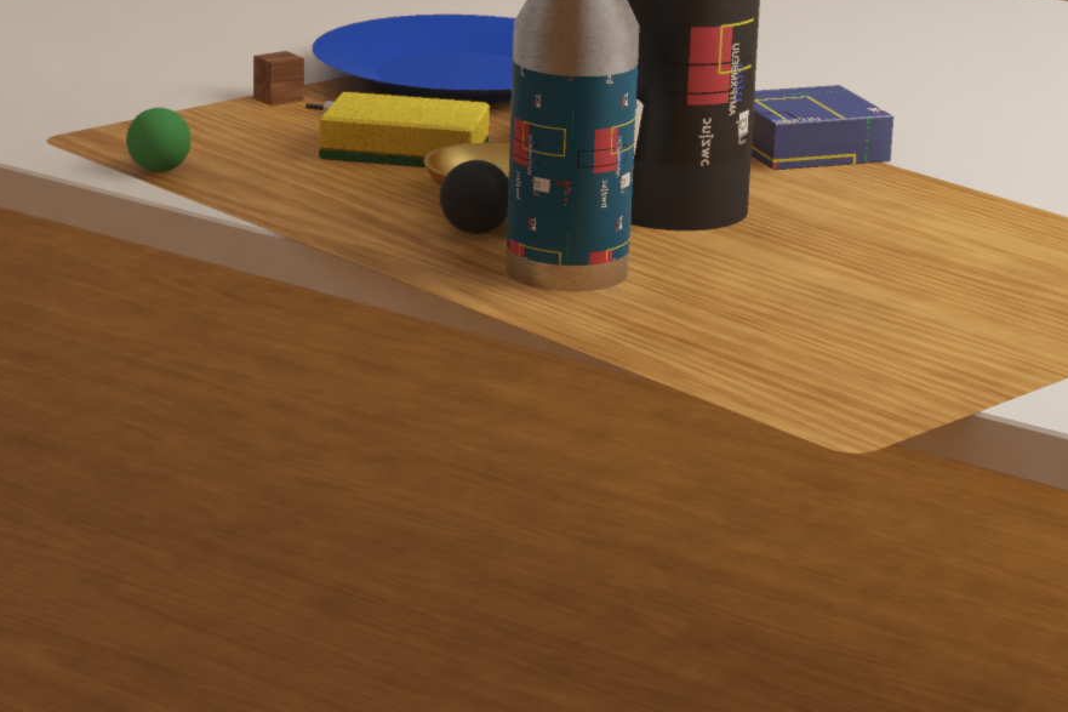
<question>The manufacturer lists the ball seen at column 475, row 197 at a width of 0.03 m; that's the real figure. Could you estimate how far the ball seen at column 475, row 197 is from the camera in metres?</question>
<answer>1.27 m from the camera.</answer>
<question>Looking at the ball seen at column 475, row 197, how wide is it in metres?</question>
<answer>0.03 m</answer>
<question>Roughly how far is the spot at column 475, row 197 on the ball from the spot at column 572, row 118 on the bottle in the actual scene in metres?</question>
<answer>I get 0.09 m.</answer>
